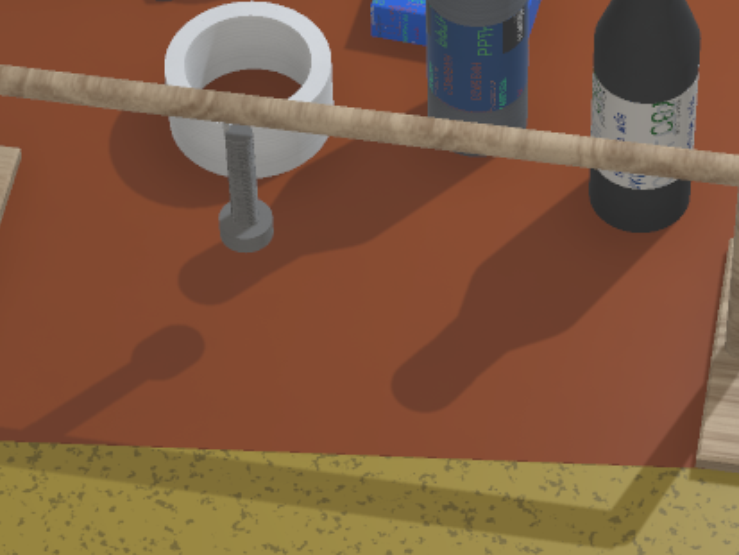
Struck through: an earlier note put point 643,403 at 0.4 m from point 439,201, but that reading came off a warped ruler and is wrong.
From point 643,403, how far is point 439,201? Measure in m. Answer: The direct distance between point 643,403 and point 439,201 works out to 0.19 m.
